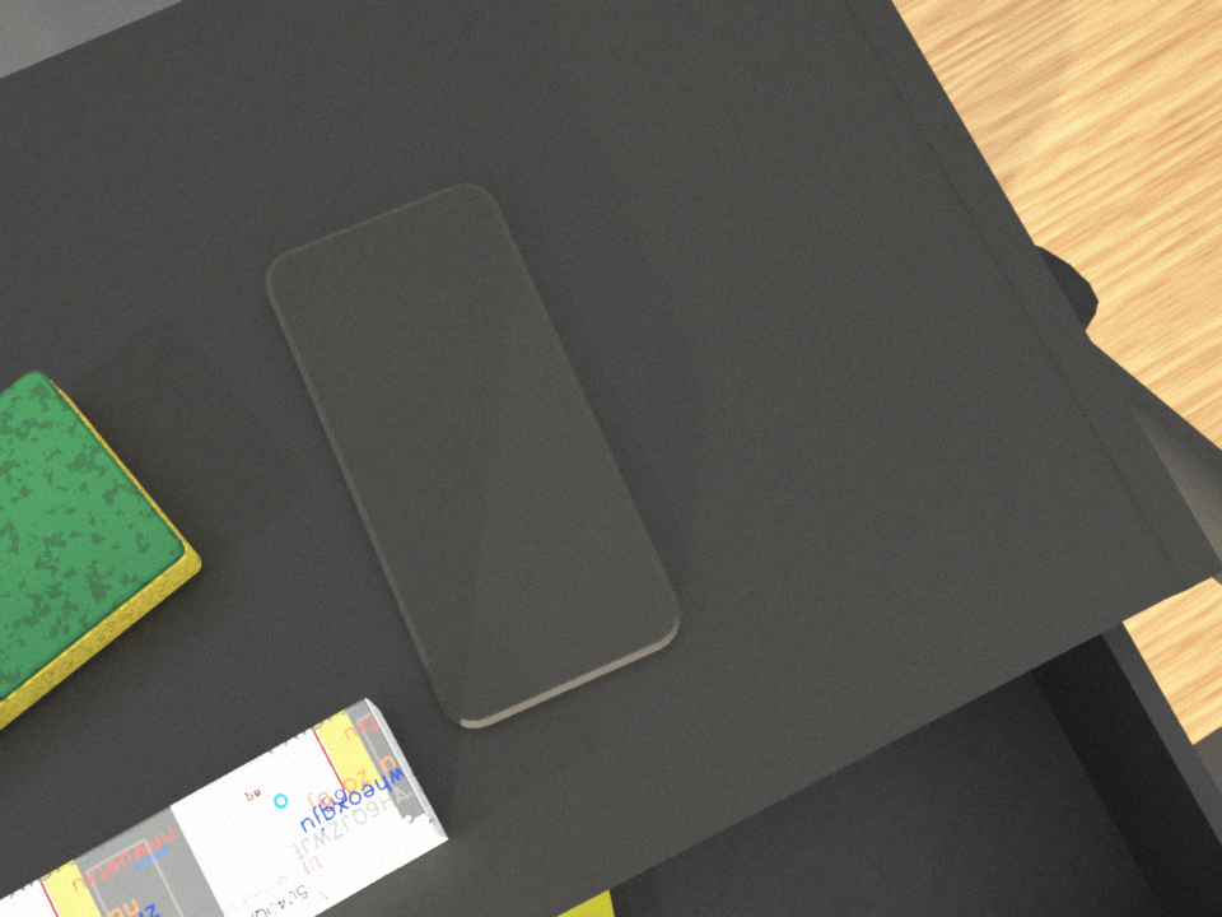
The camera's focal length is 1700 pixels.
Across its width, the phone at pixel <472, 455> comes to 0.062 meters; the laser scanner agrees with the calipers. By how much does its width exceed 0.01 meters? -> Going by the figure you gave, it's 0.052 meters.
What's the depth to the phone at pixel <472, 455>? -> The scene depth at the phone at pixel <472, 455> is 0.418 meters.
